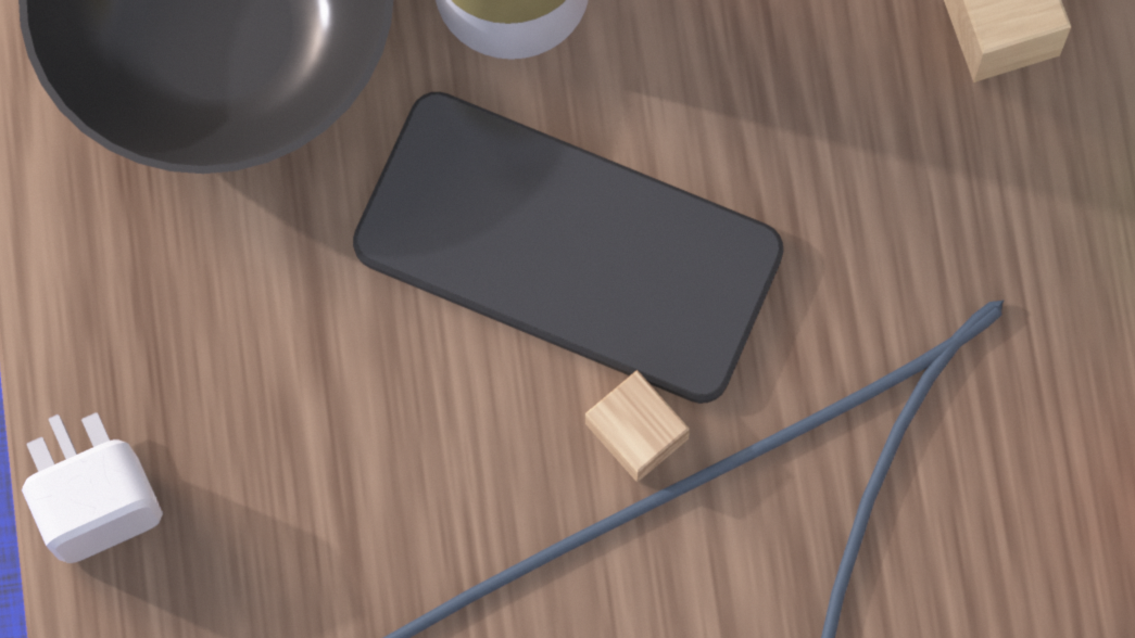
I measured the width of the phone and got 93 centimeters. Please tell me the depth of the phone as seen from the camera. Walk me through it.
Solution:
93 centimeters can't be right, so I'll go by the picture.
Physical size ≈ 7.4 cm
Edge pixels: (531, 334), (604, 157)
Apparent size = sqrt((604 - 531)^2 + (334 - 157)^2) = 191 px
Focal length ≈ 3320 px
Distance from the camera = focal length * physical size / apparent size = 3320 * 7.4 / 191 = 128.6 cm
